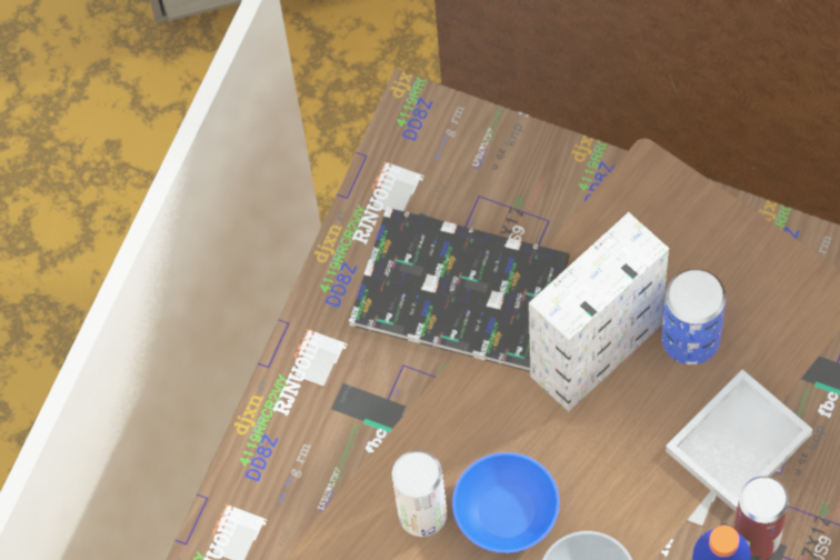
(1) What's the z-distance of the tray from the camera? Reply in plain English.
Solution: The distance from the camera to the tray is 308 cm.
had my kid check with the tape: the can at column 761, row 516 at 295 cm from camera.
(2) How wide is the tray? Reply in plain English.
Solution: In reality, the tray is 13 cm wide.
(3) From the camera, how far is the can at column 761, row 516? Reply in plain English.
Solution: Seen from the camera, the can at column 761, row 516 lies at a depth of 295 cm.
